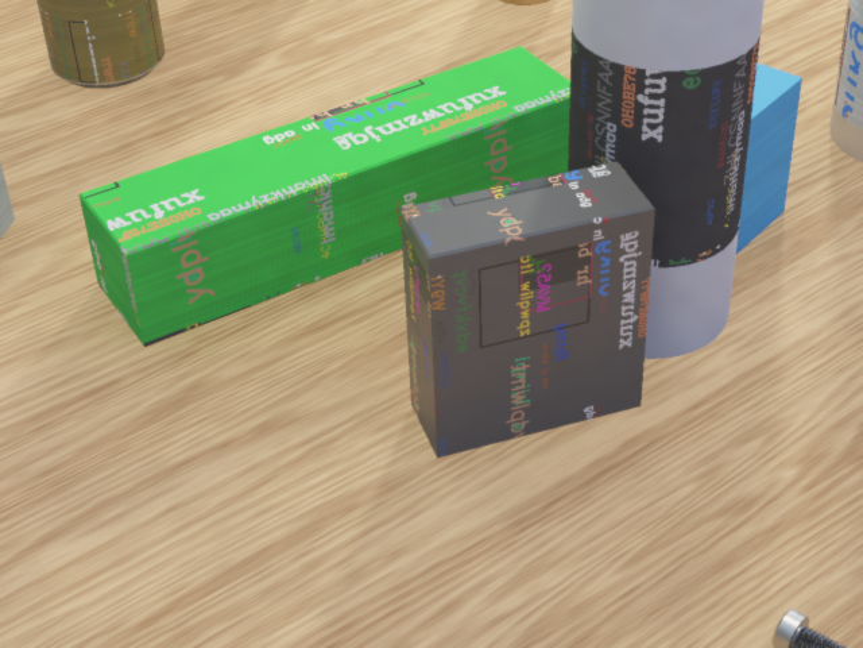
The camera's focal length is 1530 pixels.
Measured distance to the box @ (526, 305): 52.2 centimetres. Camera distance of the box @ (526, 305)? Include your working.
Depth = 52.2 cm, as given
There's nothing to calculate: the depth is 52.2 cm.
